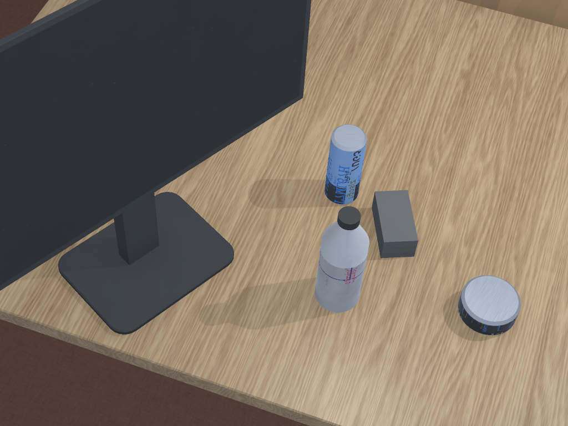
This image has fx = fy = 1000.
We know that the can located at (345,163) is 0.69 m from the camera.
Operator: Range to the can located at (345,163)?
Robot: 0.69 m
